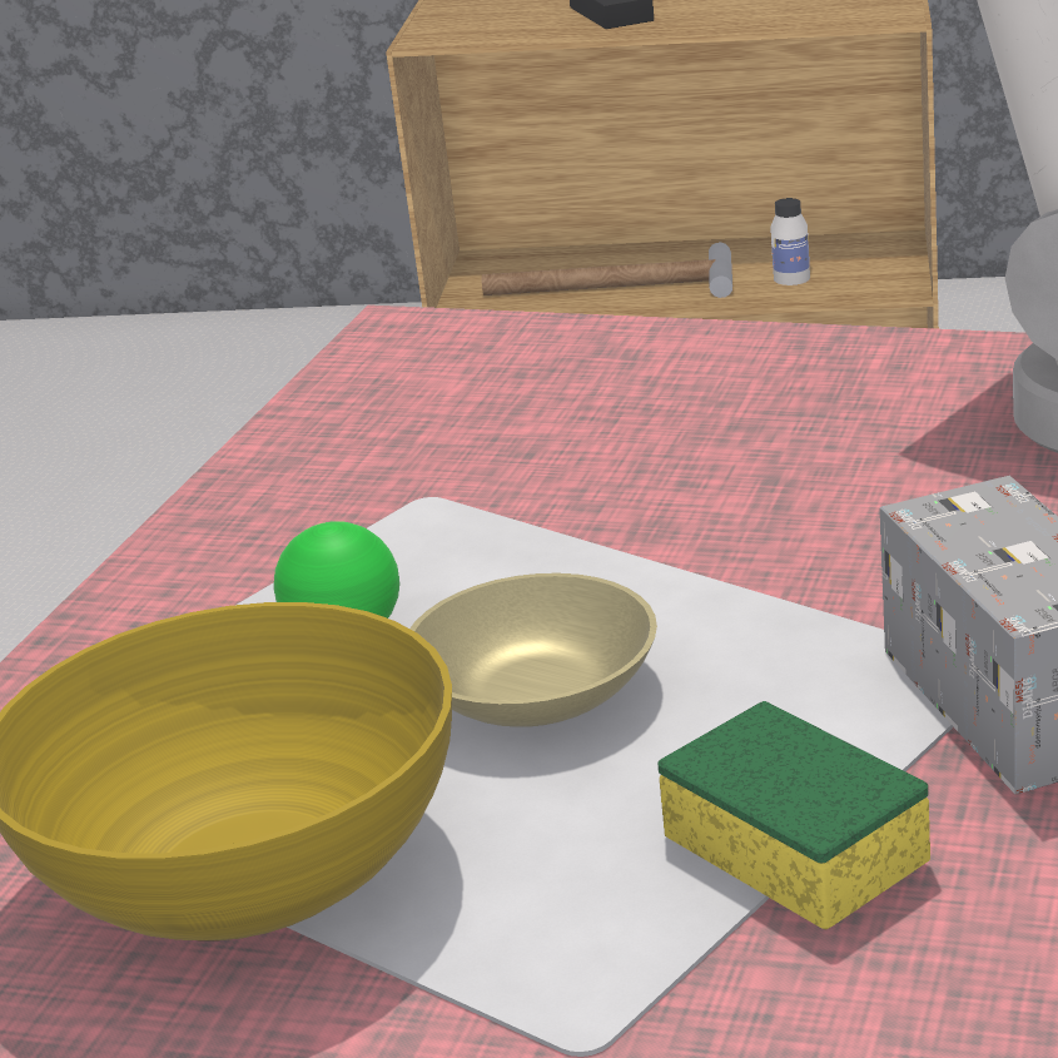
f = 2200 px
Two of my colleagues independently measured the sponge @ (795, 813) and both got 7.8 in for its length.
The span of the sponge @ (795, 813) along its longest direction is 7.8 in.
